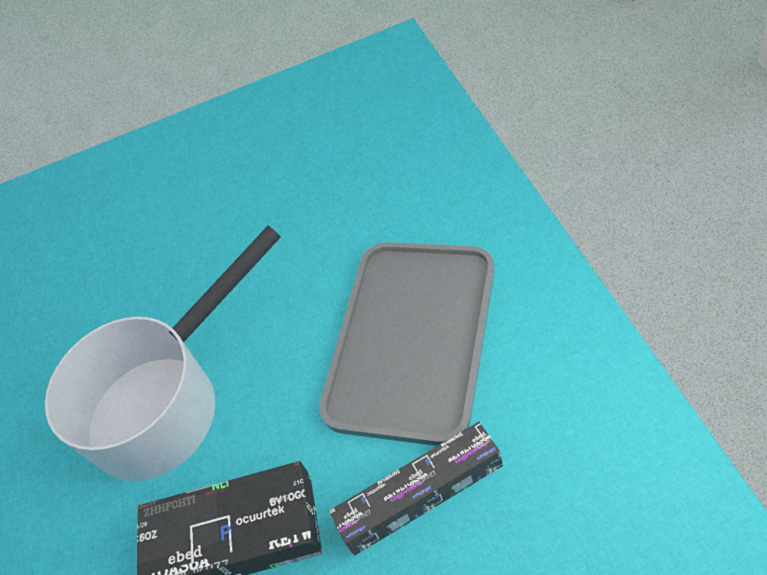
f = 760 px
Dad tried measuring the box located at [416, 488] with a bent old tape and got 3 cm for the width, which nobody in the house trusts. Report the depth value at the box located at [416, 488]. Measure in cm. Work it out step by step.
True span ~ 5.2 cm
Edge pixels: (404, 466), (430, 510)
Span in pixels = sqrt((430 - 404)**2 + (510 - 466)**2) = 51 px
Depth = focal length * true span / span in pixels = 760 * 5.2 / 51 = 77.5 cm
